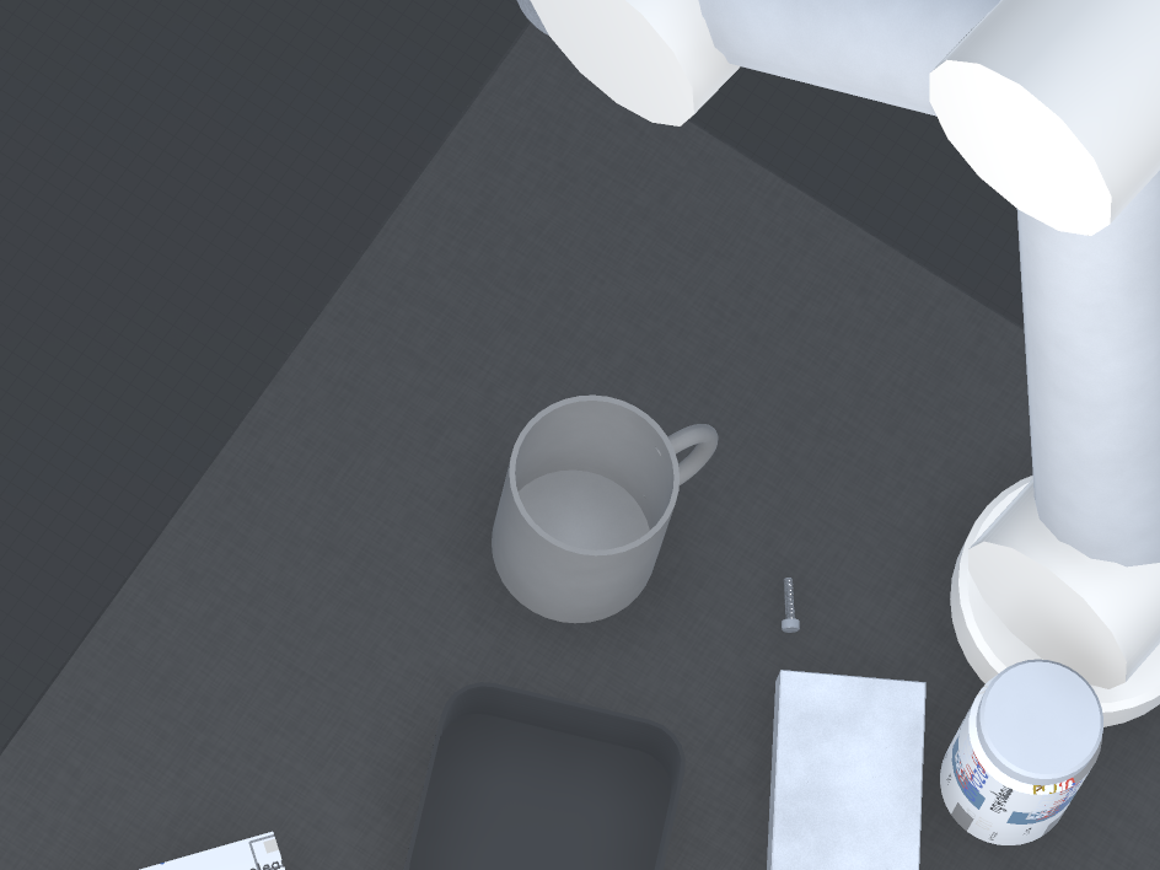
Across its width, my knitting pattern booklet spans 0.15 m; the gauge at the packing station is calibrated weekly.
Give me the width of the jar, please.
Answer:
0.07 m.
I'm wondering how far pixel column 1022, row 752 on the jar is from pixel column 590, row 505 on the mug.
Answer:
0.29 m.
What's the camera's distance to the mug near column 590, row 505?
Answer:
2.94 m.
